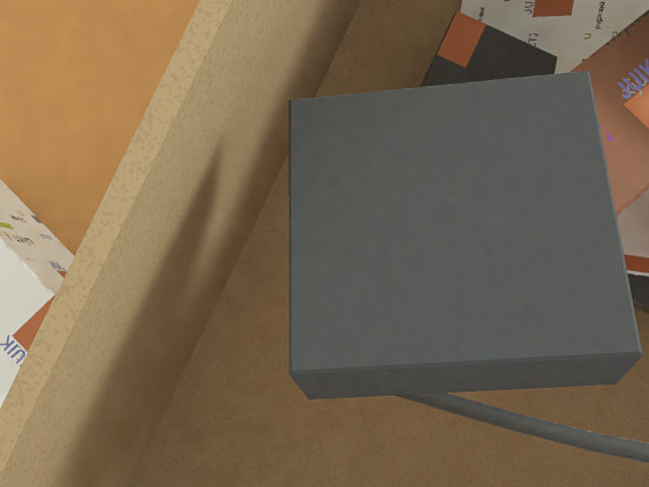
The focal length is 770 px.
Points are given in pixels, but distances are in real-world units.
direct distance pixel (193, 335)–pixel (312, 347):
7 inches.
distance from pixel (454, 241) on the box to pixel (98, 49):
11 inches.
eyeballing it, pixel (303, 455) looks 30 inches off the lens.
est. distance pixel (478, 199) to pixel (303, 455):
9 inches.
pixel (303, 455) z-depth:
15 inches.
